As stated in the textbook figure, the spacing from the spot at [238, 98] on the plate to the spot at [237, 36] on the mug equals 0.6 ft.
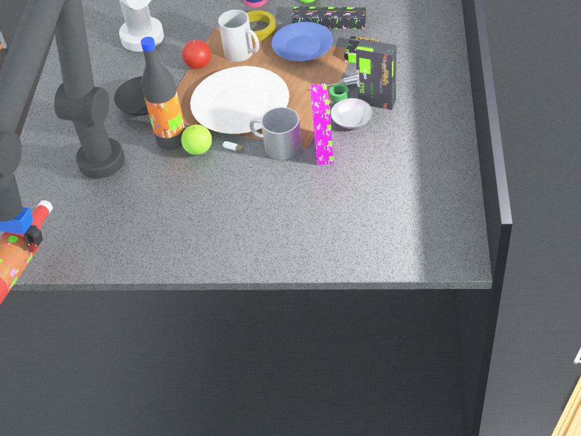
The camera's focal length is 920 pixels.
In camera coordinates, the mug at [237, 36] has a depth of 8.4 ft.
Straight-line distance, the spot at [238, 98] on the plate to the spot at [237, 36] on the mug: 0.6 ft.
